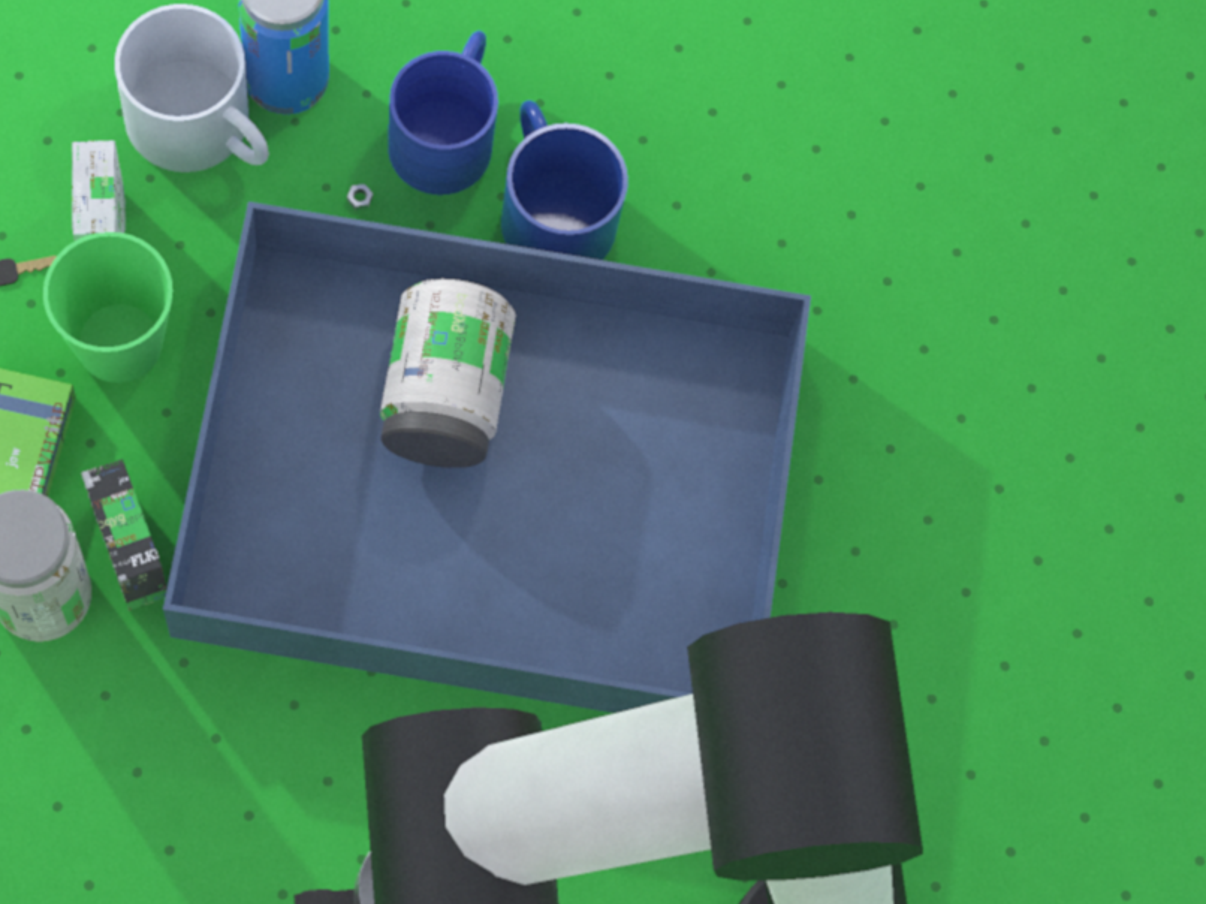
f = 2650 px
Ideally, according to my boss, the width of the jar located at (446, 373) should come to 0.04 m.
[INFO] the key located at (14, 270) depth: 1.91 m
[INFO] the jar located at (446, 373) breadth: 0.08 m
